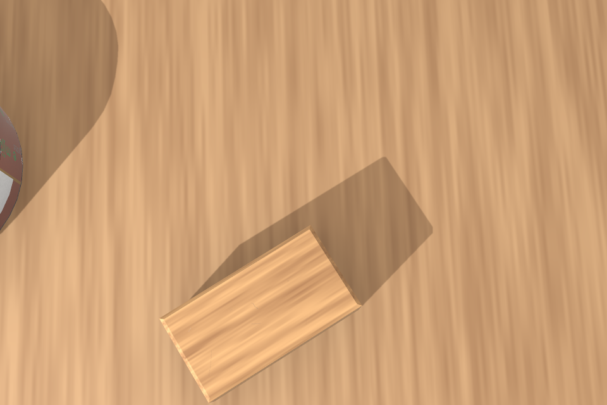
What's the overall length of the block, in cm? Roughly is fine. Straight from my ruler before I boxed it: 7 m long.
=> That 7 m doesn't fit this picture. I'd estimate 7 cm.
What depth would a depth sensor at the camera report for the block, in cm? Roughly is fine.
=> 31 cm.
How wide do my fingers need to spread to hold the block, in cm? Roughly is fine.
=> 4 cm.
